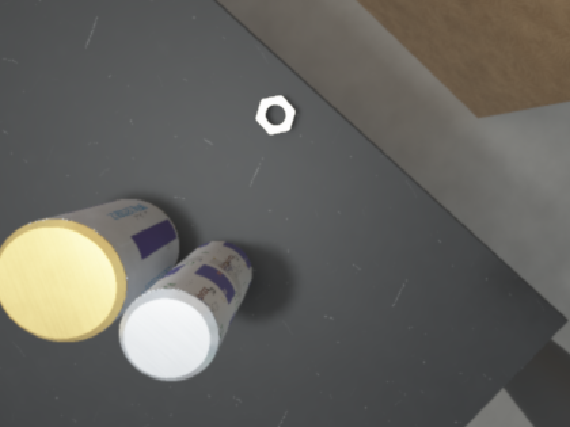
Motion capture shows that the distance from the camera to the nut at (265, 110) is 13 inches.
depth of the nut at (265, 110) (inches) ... 13
